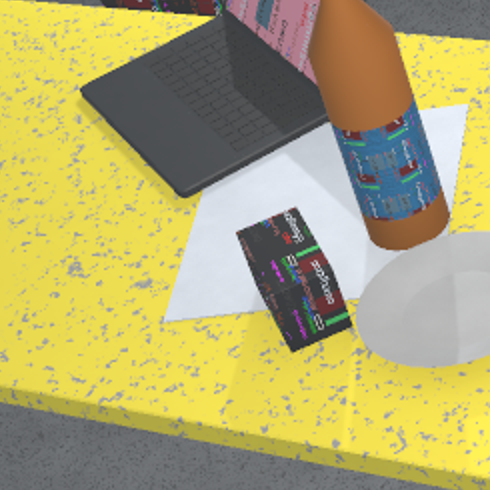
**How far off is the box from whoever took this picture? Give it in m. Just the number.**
2.13

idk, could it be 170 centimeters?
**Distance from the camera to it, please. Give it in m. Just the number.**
2.13

